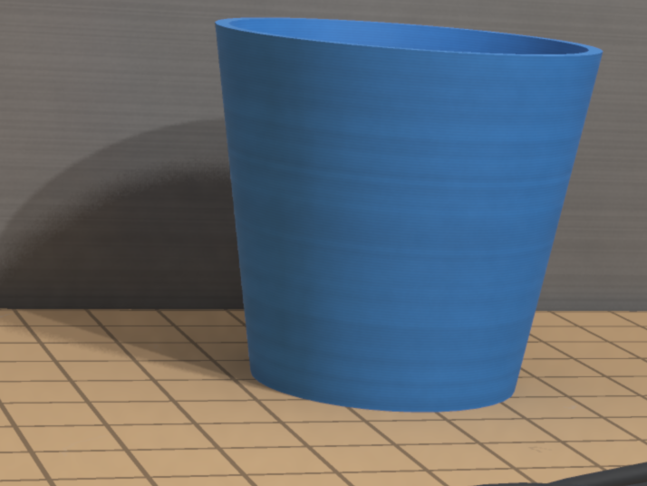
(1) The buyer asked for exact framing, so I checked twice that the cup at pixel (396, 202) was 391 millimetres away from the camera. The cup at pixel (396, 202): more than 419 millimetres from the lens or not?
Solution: nope
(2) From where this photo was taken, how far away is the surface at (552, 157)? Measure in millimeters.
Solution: 402
